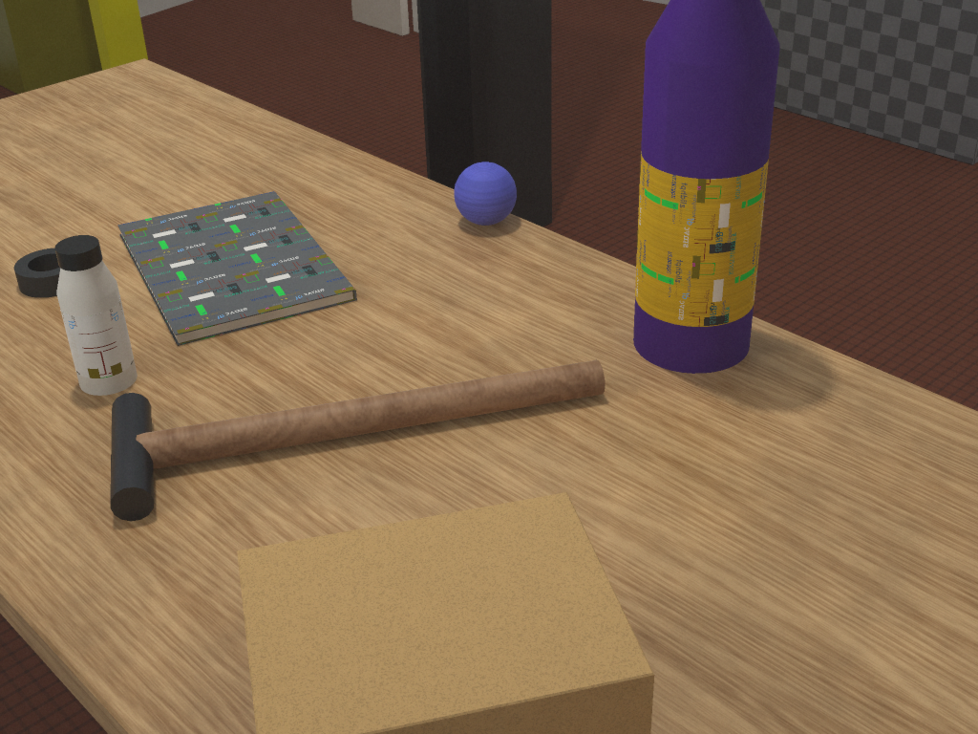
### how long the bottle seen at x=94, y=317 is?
Along its longest axis, the bottle seen at x=94, y=317 measures 11.8 centimeters.

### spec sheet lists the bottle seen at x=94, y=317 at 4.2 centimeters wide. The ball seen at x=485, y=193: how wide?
The width of the ball seen at x=485, y=193 is 5.5 centimeters.

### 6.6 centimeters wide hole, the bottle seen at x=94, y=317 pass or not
Yes.

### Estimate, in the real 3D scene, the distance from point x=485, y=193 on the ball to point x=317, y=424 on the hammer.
The straight-line distance between point x=485, y=193 on the ball and point x=317, y=424 on the hammer is 33.8 centimeters.

